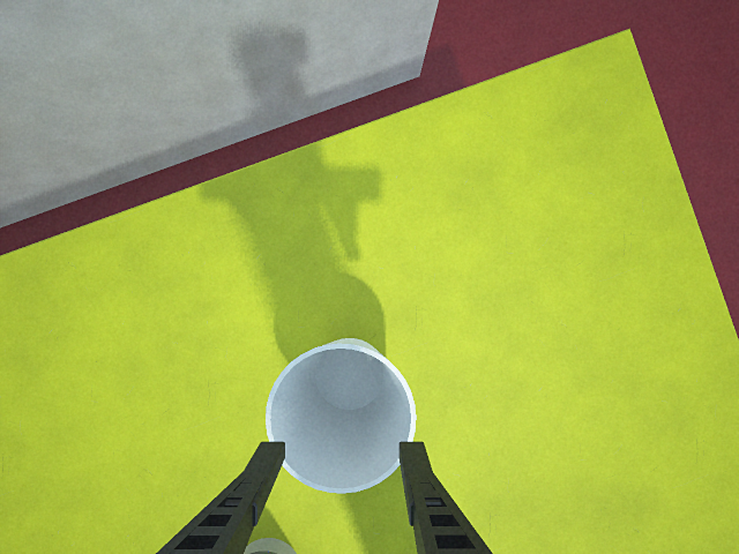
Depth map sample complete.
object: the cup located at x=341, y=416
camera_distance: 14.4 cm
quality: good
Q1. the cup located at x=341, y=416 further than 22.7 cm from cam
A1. Nope.

